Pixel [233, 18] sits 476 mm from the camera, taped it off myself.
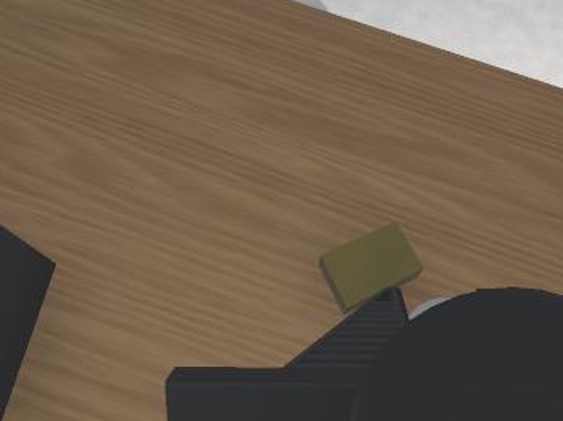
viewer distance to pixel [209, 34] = 466 mm
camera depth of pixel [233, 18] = 476 mm
